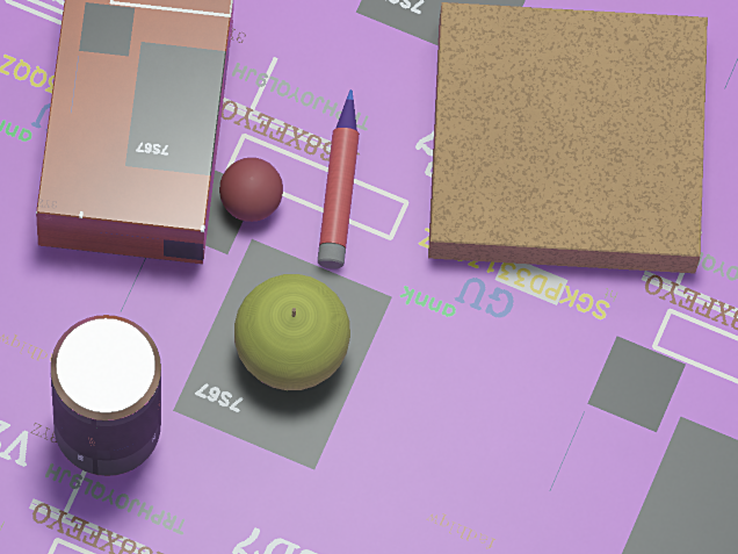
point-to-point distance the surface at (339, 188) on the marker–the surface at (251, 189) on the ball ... 0.06 m.
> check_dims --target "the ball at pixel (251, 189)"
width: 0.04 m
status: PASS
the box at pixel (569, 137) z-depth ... 3.34 m.
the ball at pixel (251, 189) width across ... 0.04 m.
